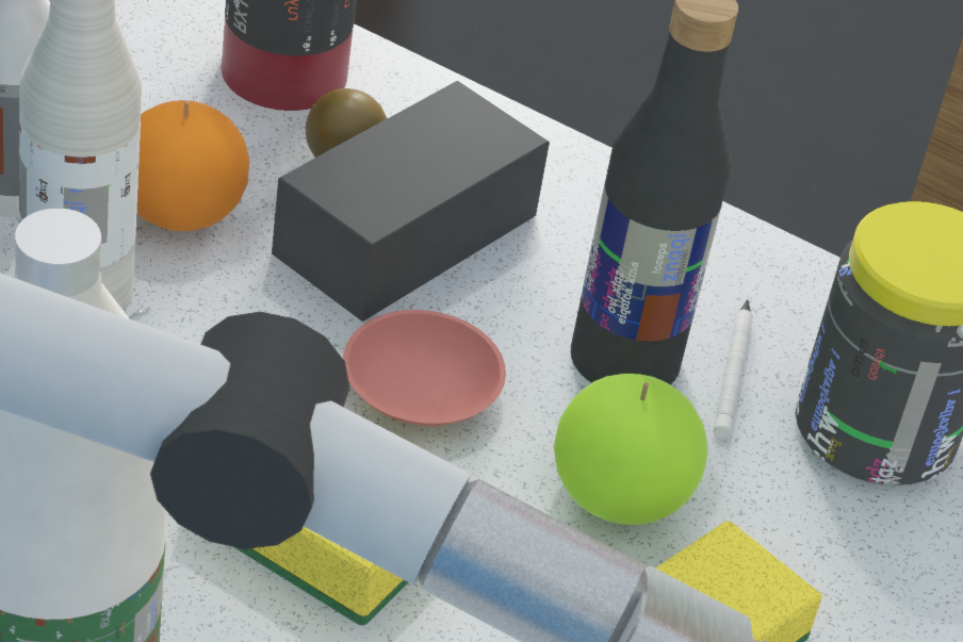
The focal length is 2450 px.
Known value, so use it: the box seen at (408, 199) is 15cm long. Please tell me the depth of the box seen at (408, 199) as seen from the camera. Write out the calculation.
True size ≈ 15.0 cm, as given
Opposite edges: (290, 268), (524, 125)
Size in the image = √((524 − 290)² + (268 − 125)²) = 274 px
Distance from the camera = focal length × true size ÷ size in the image = 2450 × 15.0 ÷ 274 = 134.1 cm
